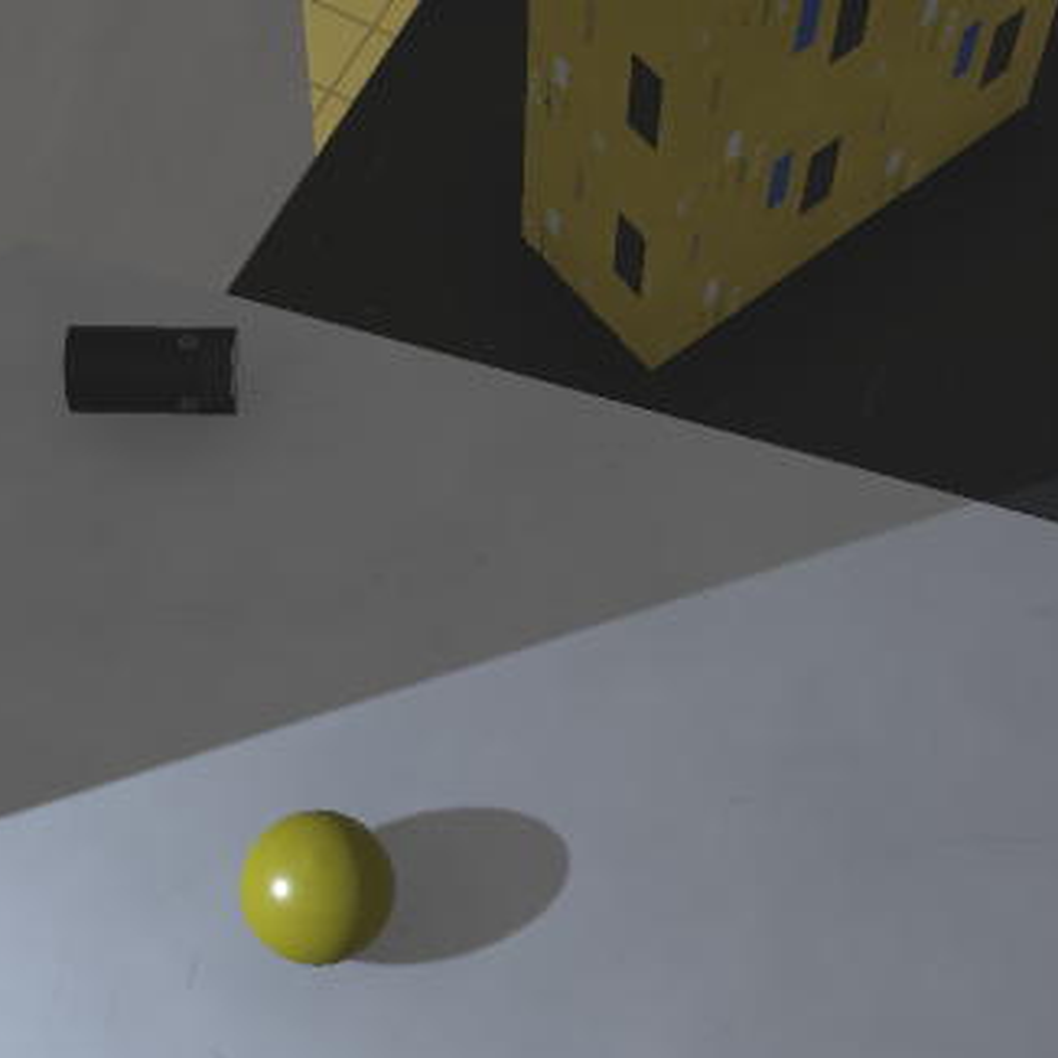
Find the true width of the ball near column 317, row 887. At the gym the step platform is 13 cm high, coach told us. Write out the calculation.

Depth ≈ 74.0 cm
Endpoints: (242, 888), (395, 888)
Apparent span = 395 - 242 = 153 px
Focal length ≈ 2750 px
Actual span = depth · apparent span / focal length = 74.0 · 153 / 2750 = 4.1 cm
